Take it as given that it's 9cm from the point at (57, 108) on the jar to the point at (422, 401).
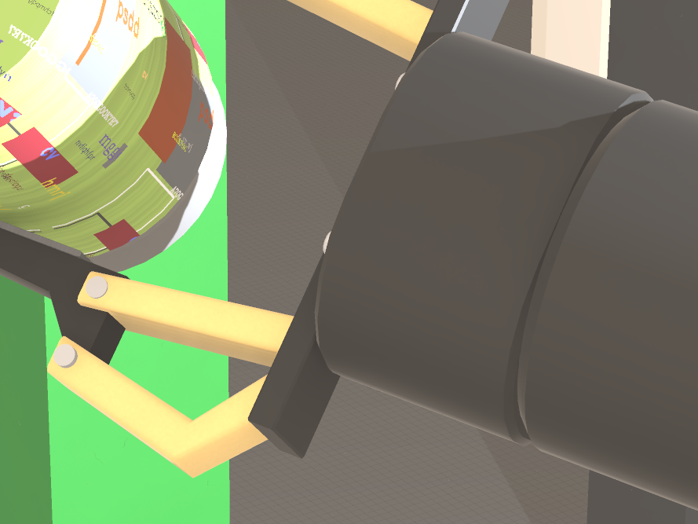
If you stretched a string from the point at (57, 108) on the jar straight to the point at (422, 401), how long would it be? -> 9cm.
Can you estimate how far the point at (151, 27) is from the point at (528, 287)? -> 10.3cm.
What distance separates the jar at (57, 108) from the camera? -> 54.2cm.
